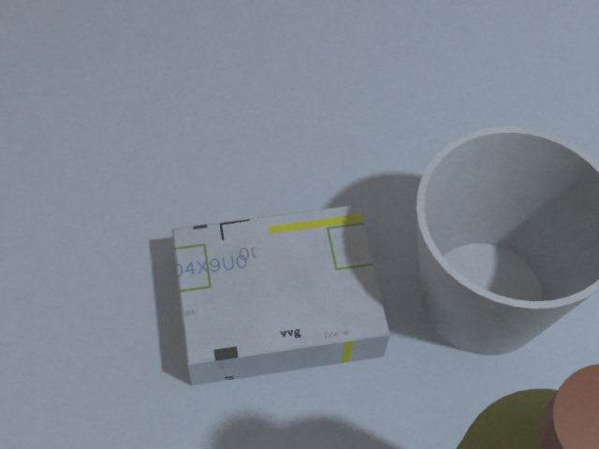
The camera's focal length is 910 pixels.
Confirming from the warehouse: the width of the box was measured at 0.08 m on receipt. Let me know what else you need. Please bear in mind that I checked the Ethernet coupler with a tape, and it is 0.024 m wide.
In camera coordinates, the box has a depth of 0.37 m.
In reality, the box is 0.08 m wide.
